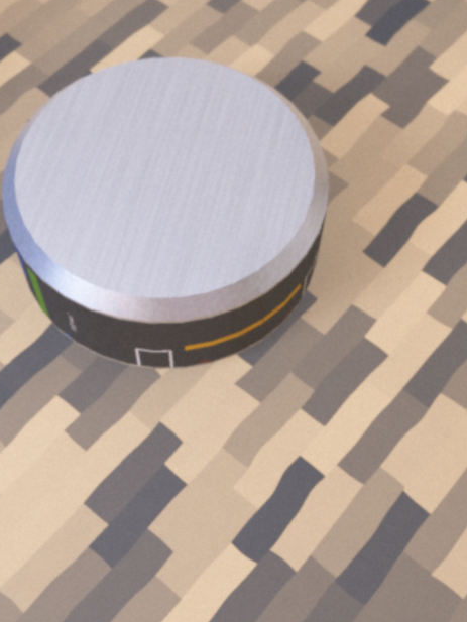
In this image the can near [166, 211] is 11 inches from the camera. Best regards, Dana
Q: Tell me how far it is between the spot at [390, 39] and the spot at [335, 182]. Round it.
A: 3 inches
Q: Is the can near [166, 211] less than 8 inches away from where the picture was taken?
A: no
